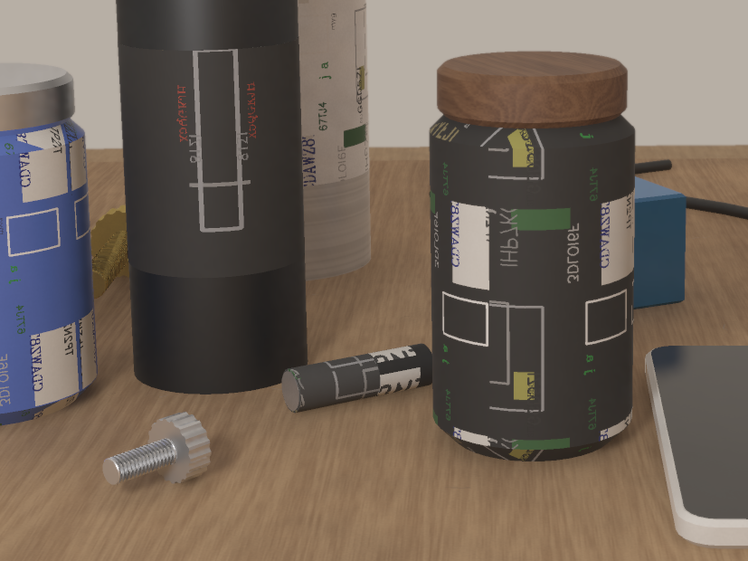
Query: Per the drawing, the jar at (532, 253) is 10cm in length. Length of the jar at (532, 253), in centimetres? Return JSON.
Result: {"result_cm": 10}
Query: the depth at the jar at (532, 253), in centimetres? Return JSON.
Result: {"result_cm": 39.7}
